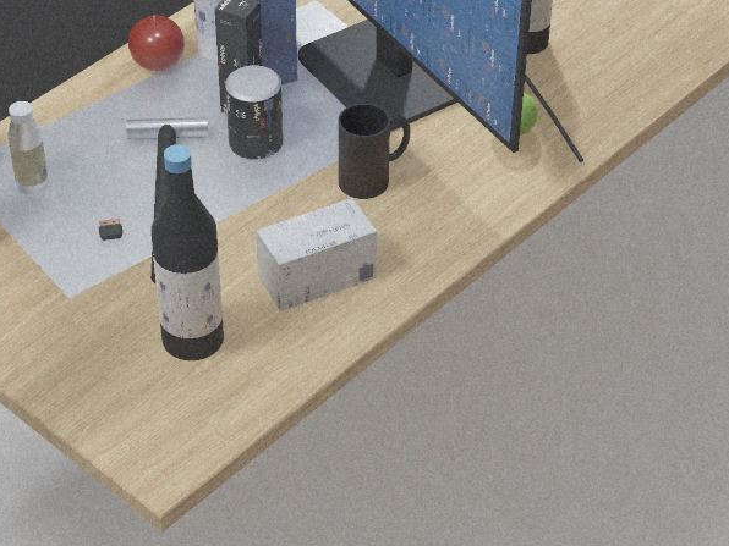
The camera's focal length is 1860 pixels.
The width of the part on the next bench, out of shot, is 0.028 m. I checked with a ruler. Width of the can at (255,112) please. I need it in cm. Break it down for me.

Depth ~ 245.8 cm
Endpoints: (228, 114), (281, 111)
Apparent size = sqrt((281 - 228)**2 + (114 - 111)**2) = 53 px
Real size = depth * apparent size / focal length = 245.8 * 53 / 1860 = 7.0 cm
